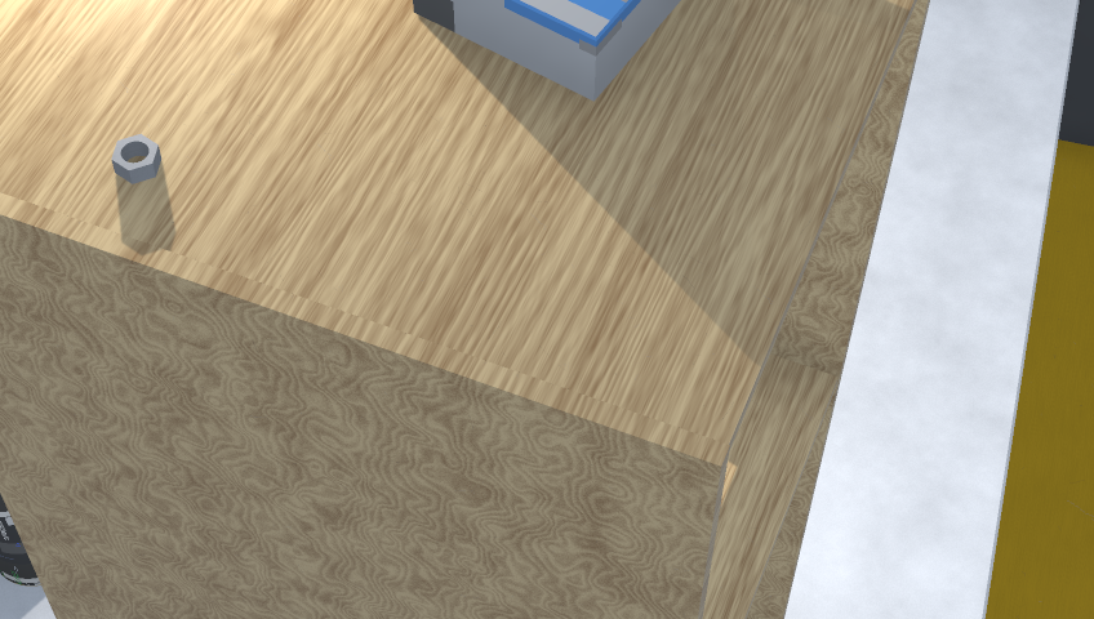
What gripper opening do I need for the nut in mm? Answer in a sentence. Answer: The nut measures 14 mm across.
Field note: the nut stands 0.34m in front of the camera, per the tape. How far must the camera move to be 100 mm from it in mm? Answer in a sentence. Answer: That comes to 240 mm.
